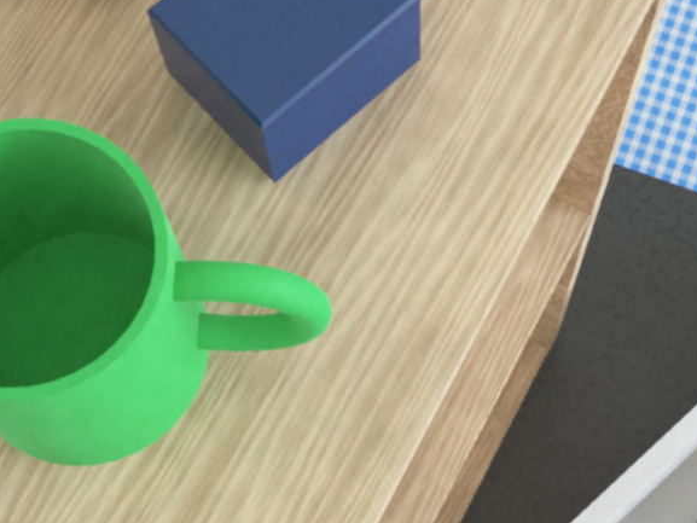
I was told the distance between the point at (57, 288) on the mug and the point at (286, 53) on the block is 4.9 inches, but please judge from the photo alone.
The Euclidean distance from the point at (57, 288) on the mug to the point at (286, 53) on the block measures 3.7 inches.
